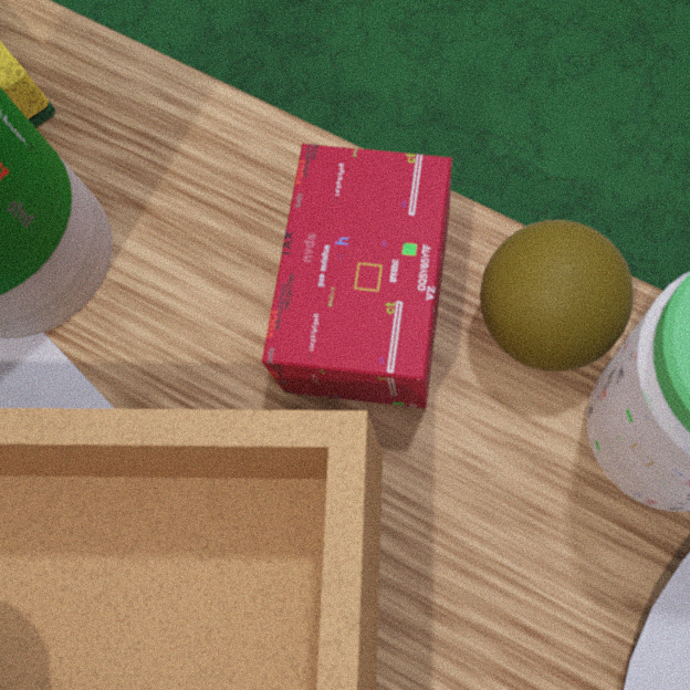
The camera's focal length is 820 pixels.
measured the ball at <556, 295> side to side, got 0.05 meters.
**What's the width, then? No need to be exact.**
0.05 meters

